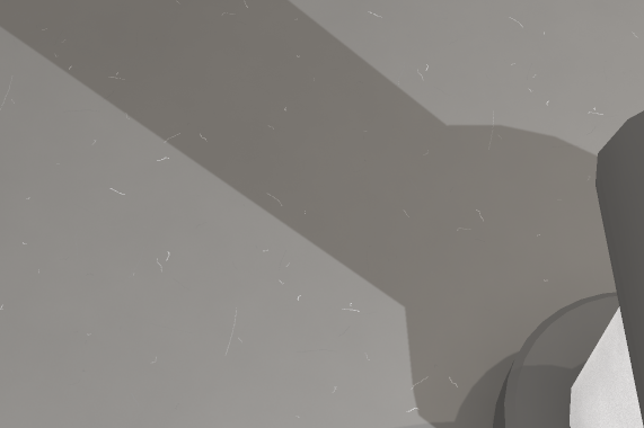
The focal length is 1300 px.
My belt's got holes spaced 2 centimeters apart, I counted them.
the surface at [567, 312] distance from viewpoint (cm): 59.6
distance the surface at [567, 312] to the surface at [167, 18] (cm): 27.4
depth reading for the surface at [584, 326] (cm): 59.3
